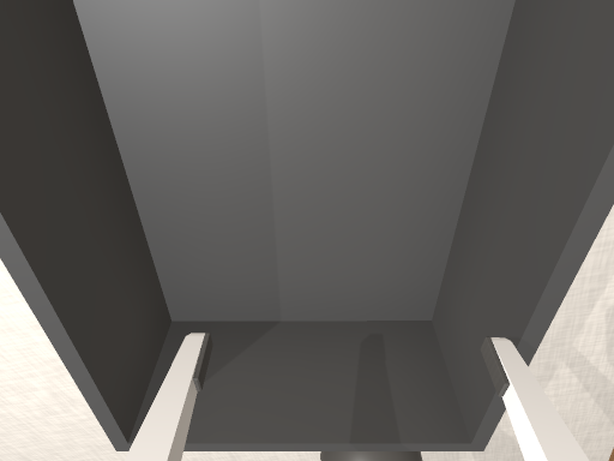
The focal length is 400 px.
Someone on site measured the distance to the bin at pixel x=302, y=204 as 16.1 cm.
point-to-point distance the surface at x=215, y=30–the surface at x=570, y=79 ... 9.9 cm
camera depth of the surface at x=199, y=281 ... 18.6 cm
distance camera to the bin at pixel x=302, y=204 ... 16.1 cm
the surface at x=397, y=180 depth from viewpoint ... 15.4 cm
